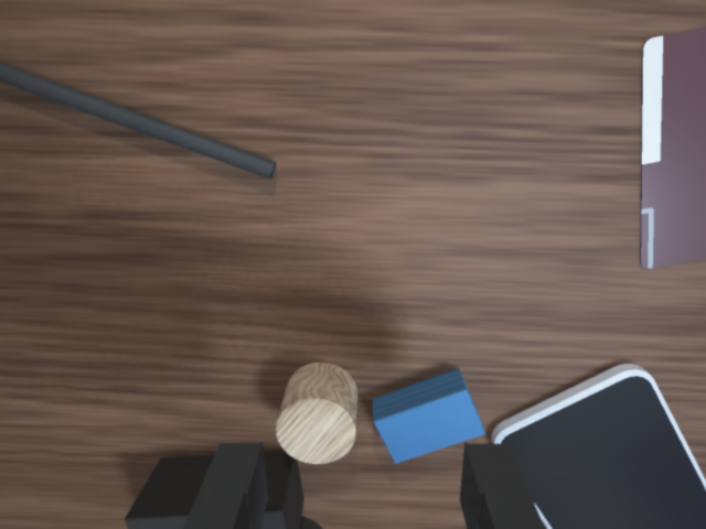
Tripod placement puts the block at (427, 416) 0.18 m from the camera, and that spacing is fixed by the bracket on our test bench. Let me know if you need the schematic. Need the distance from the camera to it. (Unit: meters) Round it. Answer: 0.18 m
